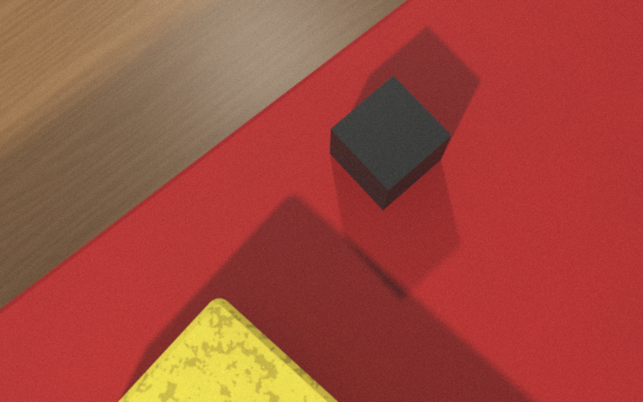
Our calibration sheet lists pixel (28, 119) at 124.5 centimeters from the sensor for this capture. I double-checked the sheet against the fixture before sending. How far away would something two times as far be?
249 centimeters
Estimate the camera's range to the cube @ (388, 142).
32.7 centimeters
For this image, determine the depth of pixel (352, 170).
34.6 centimeters
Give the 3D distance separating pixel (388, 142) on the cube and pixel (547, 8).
9.4 centimeters
